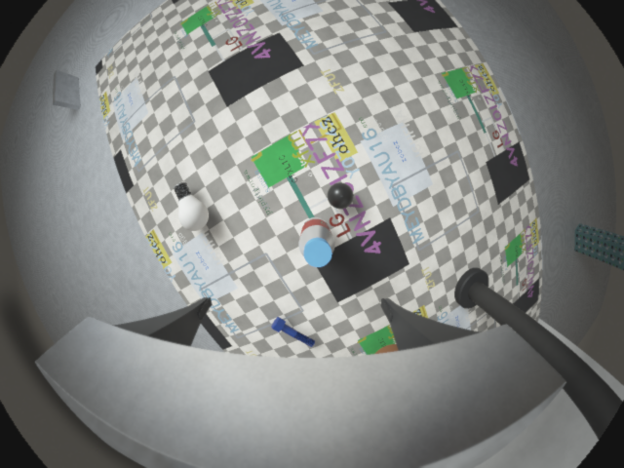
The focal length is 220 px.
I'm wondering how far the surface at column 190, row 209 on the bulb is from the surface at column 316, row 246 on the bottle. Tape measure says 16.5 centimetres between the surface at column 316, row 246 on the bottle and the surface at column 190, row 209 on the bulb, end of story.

16.5 centimetres

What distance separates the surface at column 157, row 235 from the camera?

28.2 centimetres

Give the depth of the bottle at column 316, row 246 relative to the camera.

18.4 centimetres

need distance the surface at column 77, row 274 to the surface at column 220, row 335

151.3 centimetres

